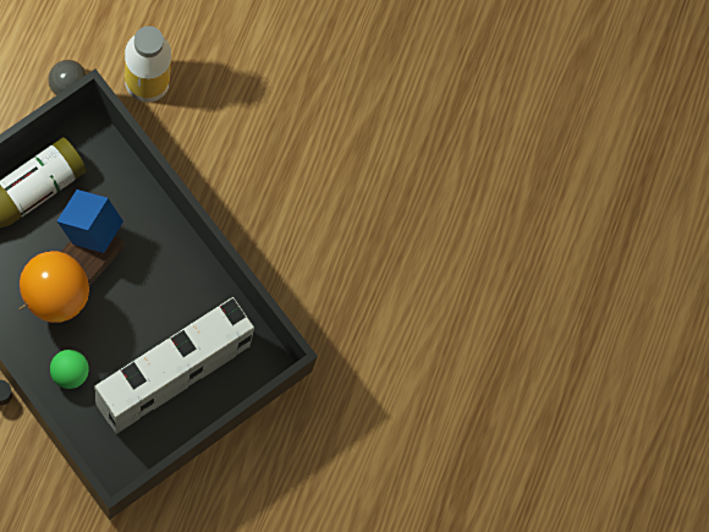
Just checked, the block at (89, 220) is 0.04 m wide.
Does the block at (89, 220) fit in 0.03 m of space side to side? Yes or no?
No
